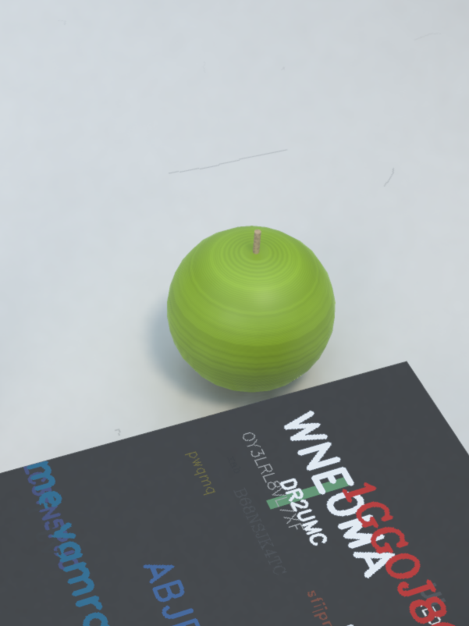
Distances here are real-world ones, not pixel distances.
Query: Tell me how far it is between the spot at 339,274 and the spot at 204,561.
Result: 212 mm
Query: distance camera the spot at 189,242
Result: 566 mm
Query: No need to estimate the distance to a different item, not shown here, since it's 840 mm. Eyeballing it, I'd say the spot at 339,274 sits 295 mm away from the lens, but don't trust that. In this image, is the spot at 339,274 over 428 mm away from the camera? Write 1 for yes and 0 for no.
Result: 1
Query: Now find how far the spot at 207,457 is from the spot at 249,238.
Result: 110 mm
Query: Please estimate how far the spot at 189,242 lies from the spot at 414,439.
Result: 189 mm
